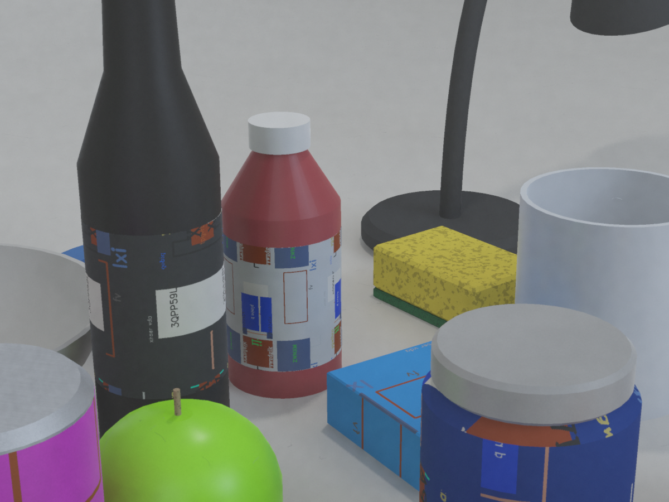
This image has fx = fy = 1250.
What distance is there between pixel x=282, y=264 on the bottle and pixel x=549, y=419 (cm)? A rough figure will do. 21cm
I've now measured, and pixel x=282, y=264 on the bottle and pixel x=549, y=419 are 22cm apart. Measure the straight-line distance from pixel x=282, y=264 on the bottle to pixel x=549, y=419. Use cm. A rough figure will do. 22cm
